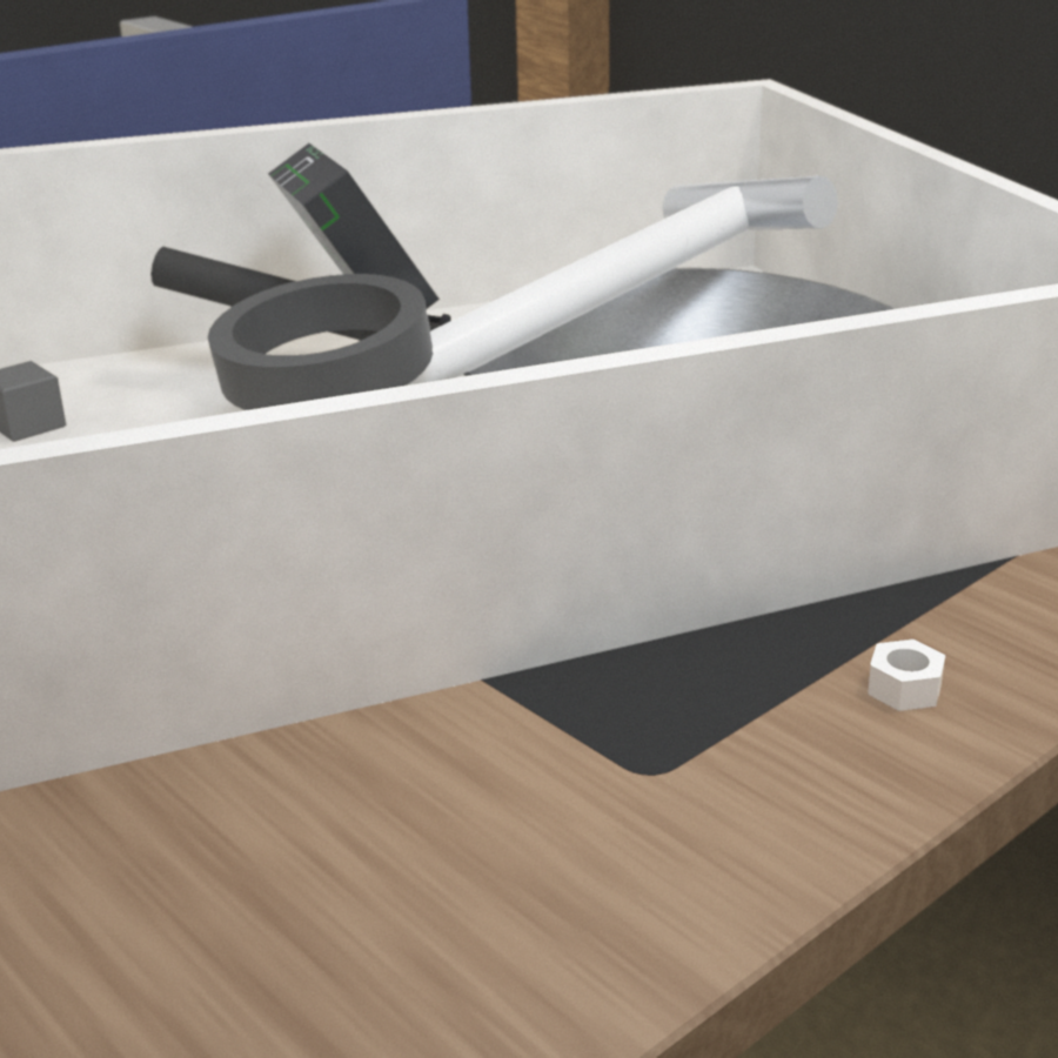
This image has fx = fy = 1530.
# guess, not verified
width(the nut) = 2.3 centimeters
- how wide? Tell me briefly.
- My estimate is 2.6 centimeters.
